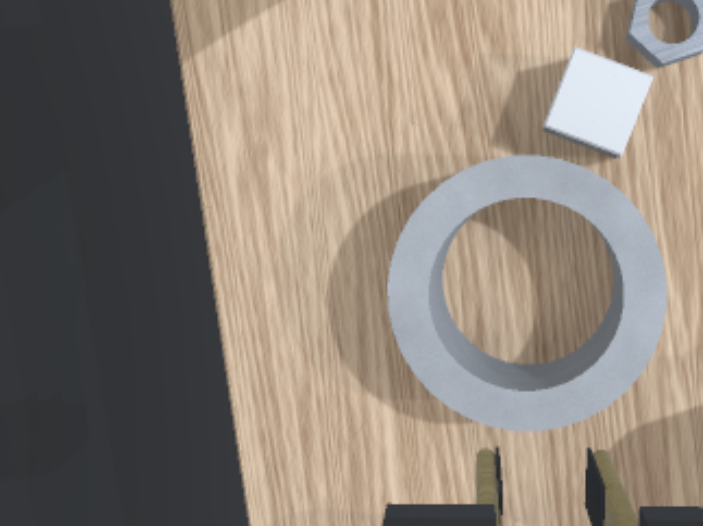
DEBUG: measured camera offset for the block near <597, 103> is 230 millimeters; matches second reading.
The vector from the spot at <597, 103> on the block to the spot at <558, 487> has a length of 125 millimeters.
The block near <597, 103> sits 230 millimeters from the camera.
